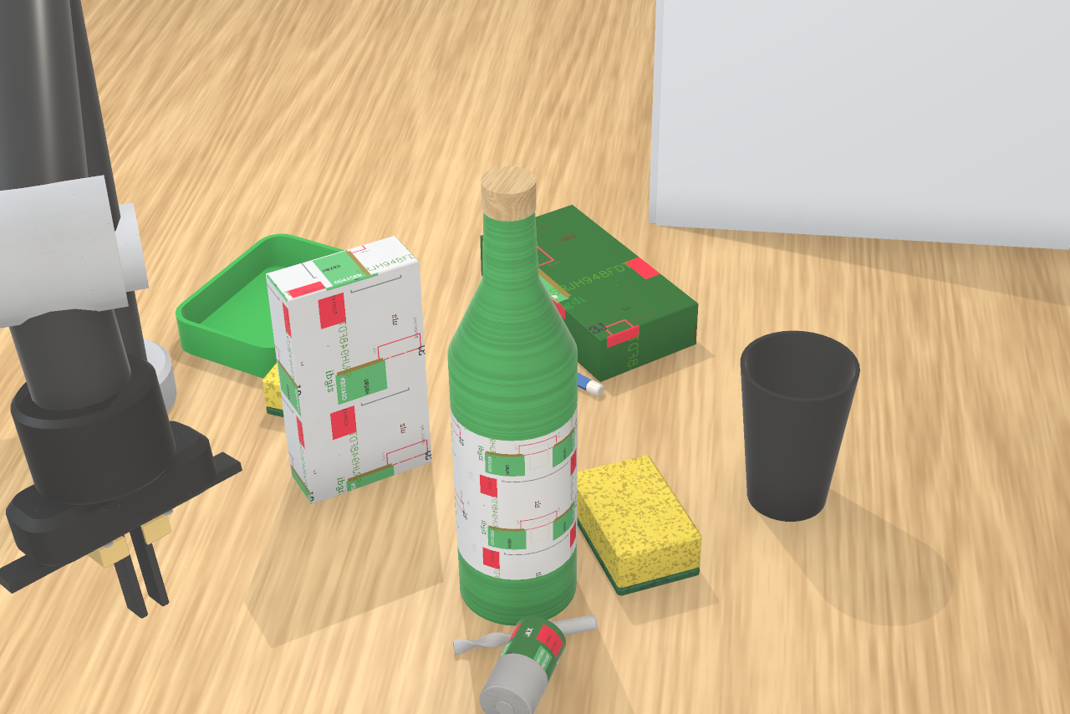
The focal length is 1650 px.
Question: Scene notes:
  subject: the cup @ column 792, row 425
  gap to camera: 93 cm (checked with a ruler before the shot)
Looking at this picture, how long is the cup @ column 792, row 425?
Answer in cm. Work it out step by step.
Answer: Depth: about 93.0 cm (from the question)
Edge pixels: (800, 331), (800, 520)
Size in pixels = 520 - 331 = 189 px
Real size = depth * size in pixels / focal length = 93.0 * 189 / 1650 = 10.7 cm
